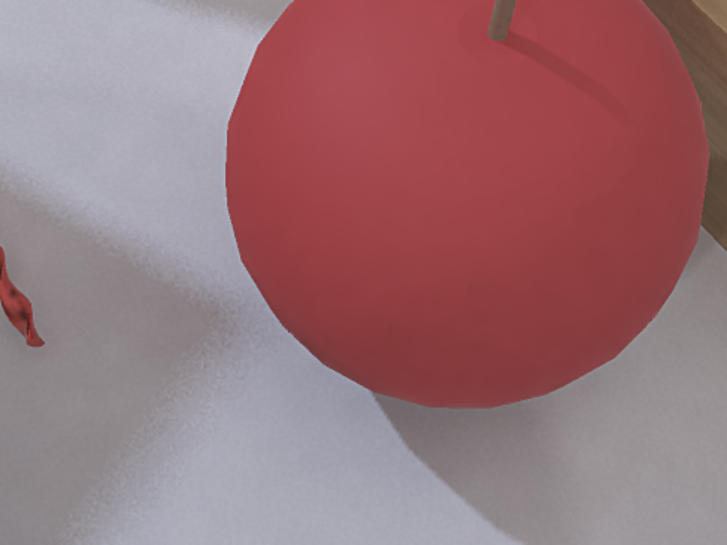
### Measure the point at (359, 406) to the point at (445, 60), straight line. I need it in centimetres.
6.9

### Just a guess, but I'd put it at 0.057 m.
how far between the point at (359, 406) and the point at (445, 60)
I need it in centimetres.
6.9

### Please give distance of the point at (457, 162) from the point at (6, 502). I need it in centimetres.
9.3

